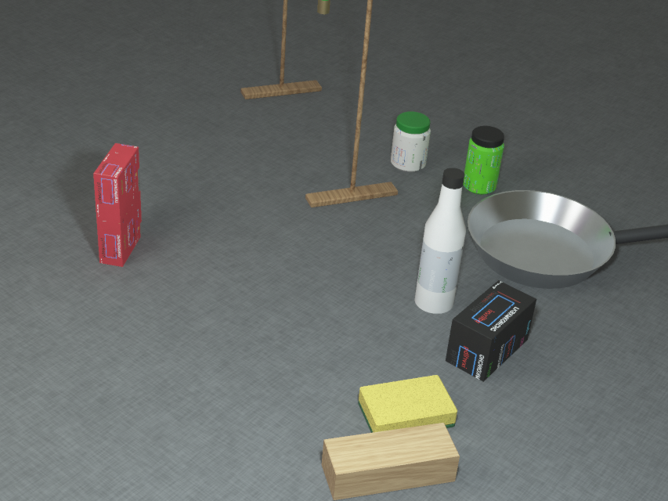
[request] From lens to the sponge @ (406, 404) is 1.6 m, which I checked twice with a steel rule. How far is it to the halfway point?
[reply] 0.8 m.
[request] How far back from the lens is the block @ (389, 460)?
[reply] 1.48 m.
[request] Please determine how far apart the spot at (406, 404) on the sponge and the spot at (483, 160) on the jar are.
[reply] 0.65 m.
